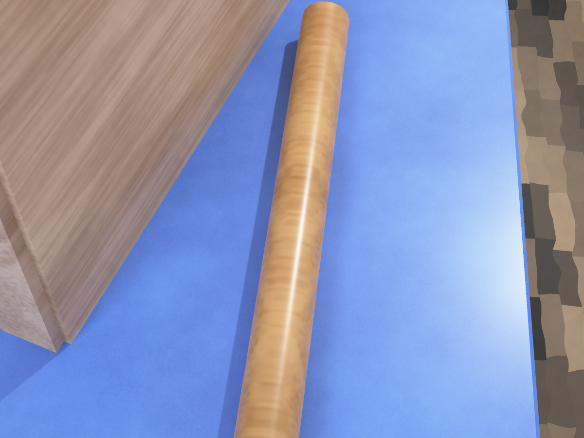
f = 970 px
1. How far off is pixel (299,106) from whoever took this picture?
Looks like 18 inches.
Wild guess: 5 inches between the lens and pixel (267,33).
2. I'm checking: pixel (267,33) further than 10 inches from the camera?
yes
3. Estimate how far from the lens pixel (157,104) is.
It's about 16 inches away.
